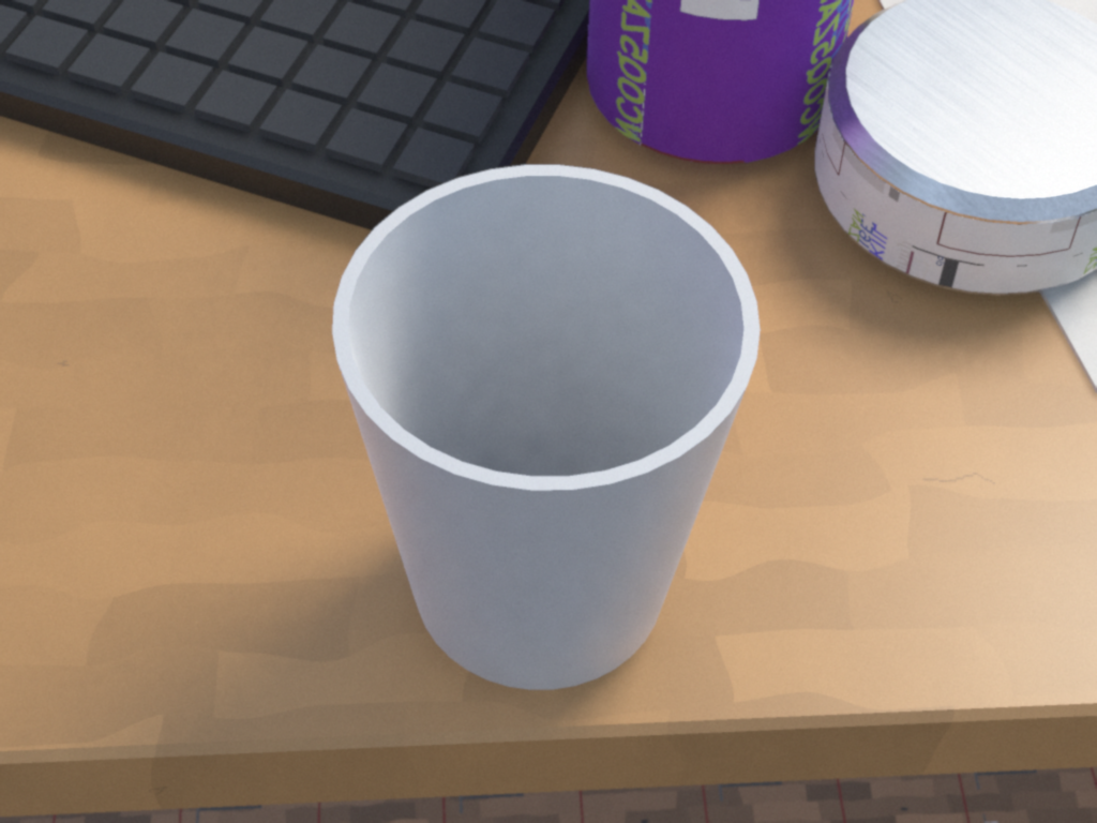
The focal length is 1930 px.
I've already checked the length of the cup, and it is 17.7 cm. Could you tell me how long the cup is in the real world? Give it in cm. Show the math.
Actual span = 17.7 cm (given)
Answer: 17.7 cm
